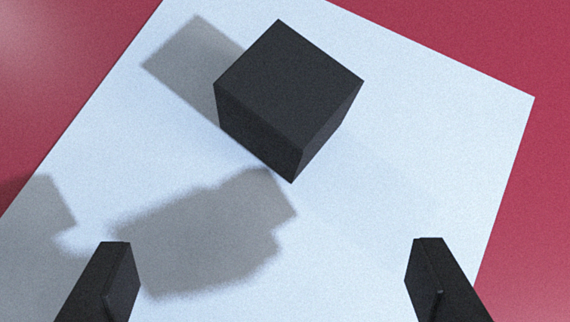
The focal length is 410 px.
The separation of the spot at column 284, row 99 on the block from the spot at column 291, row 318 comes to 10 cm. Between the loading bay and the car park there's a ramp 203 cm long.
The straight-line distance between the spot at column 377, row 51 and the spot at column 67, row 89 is 17 cm.
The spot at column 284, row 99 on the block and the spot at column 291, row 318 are 10 cm apart.
